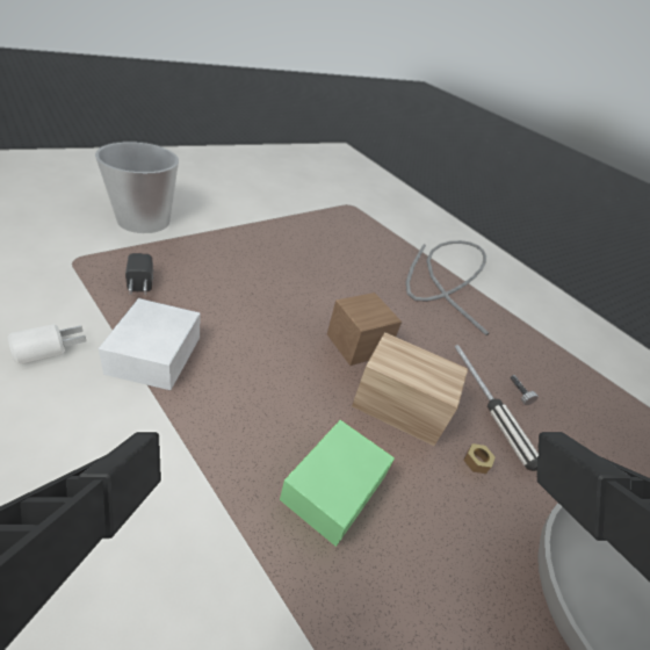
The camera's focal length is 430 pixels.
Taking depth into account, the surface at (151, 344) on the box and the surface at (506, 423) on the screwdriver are 0.296m apart.
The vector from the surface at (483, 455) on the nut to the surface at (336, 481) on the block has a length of 0.136m.
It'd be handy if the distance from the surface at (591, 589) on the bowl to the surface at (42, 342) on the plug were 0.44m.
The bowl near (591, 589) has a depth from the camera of 0.282m.
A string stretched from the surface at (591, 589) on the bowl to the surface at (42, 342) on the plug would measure 0.421m.
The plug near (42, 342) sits 0.33m from the camera.
